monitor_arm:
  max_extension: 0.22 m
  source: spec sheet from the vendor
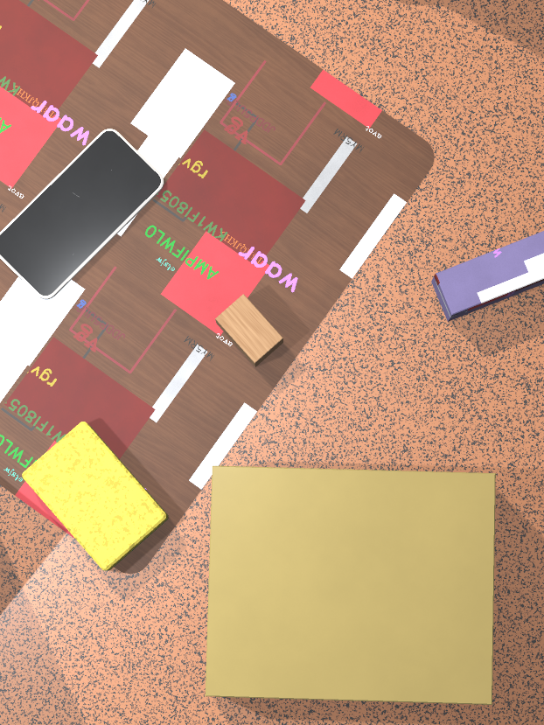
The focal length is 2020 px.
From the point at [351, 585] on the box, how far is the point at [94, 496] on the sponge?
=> That's roughly 0.22 m.
